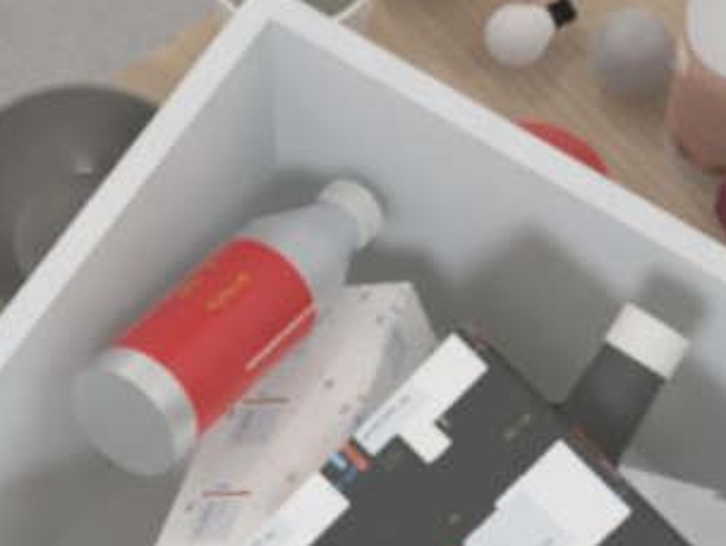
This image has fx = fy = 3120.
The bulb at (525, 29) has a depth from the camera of 153 cm.
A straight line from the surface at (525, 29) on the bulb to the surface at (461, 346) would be 37 cm long.
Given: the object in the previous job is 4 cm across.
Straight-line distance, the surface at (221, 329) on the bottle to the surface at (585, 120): 32 cm.
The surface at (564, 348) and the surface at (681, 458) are 8 cm apart.
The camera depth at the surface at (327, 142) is 138 cm.
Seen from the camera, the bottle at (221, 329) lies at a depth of 129 cm.
